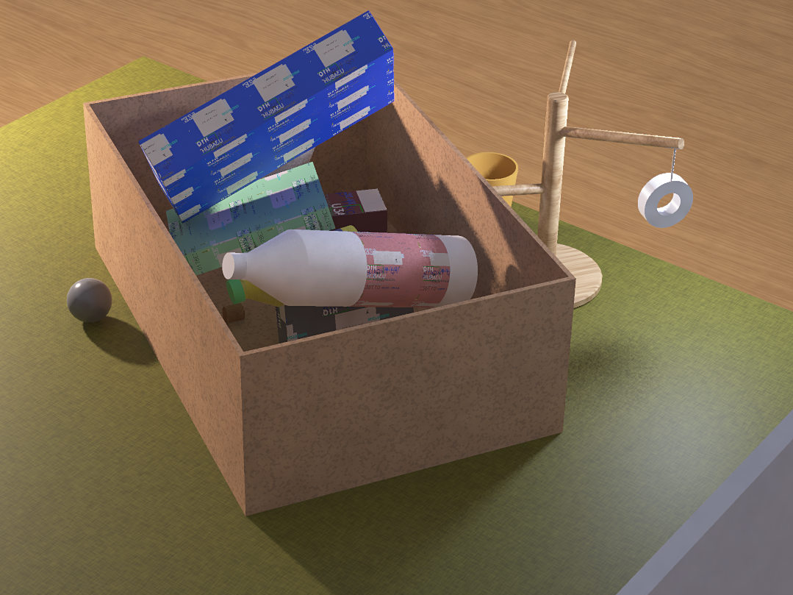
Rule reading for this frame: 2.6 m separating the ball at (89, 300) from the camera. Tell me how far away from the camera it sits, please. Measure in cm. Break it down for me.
Depth ≈ 260.0 cm, as given
Answer: 260.0 cm
